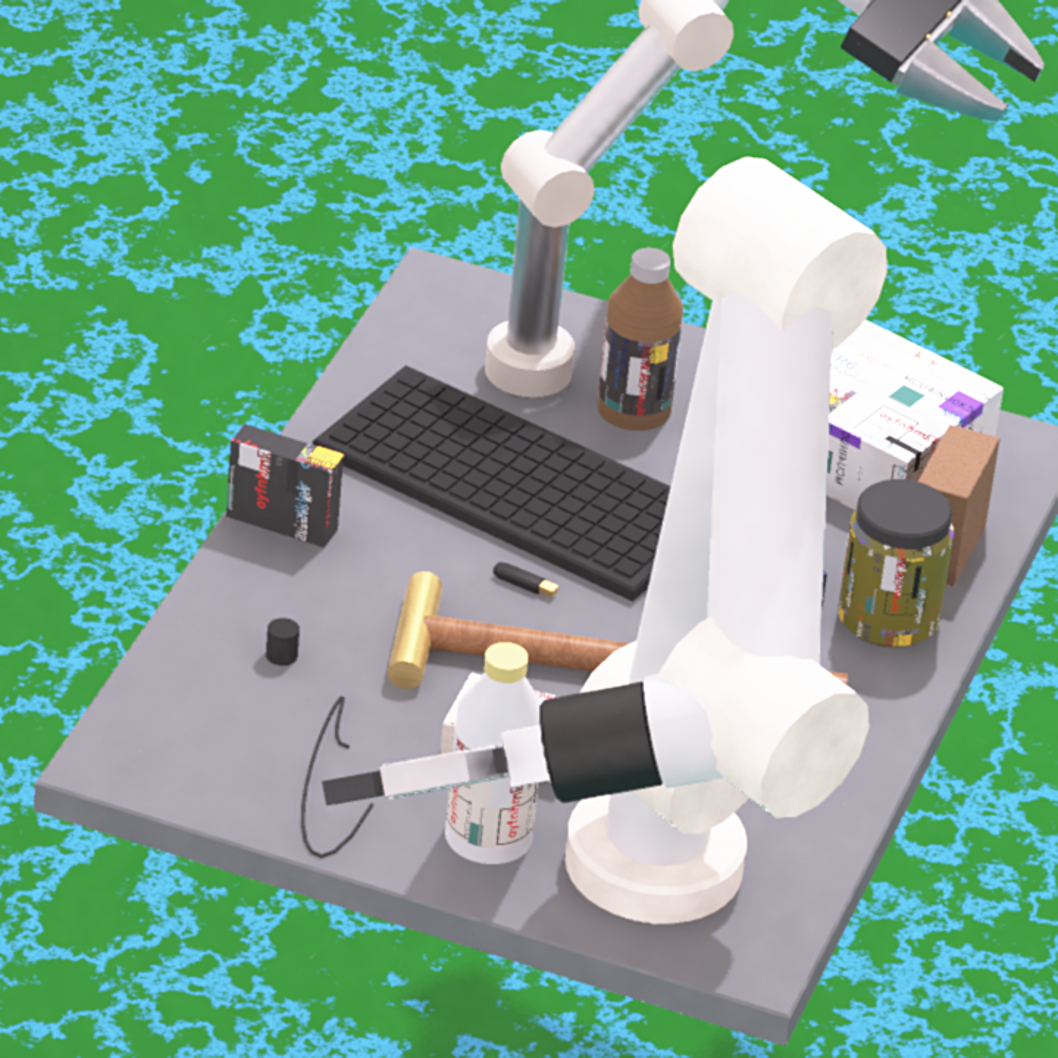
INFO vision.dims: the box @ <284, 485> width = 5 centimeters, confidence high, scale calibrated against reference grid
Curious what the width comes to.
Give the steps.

Actual size = 5.0 cm, as given
There's nothing to calculate: the width is 5.0 cm.
